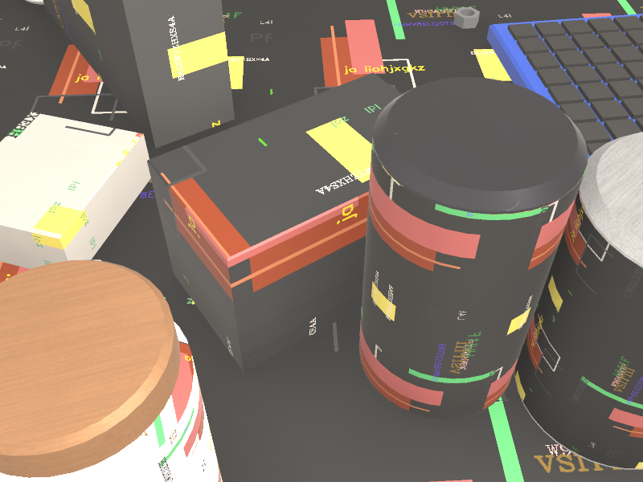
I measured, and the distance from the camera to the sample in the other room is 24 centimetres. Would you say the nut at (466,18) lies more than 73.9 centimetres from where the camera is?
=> no
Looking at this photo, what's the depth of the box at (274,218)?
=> Depth: 25.5 centimetres.
